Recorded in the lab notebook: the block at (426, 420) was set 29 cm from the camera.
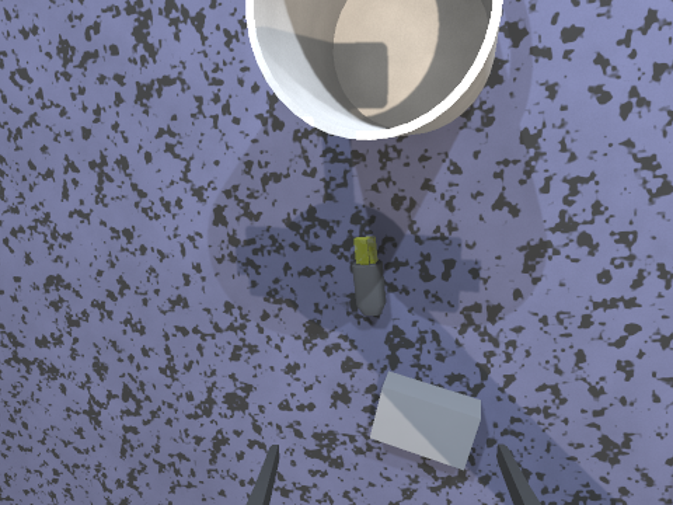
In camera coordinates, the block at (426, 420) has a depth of 29 cm.
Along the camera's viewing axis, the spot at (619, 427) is 28 cm out.
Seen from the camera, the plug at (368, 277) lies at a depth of 28 cm.
